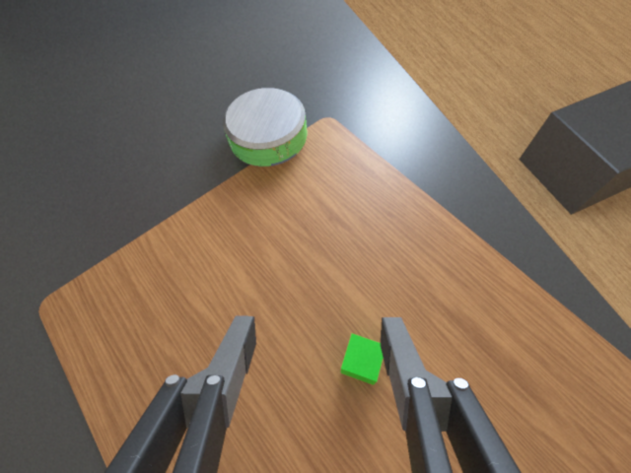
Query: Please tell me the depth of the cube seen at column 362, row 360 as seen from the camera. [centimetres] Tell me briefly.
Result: Looks like 25.2cm.
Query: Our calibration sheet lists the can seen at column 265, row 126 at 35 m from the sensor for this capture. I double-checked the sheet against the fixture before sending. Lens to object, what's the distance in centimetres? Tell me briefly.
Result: It looks closer to 35cm, so I'd double-check that 35 m.
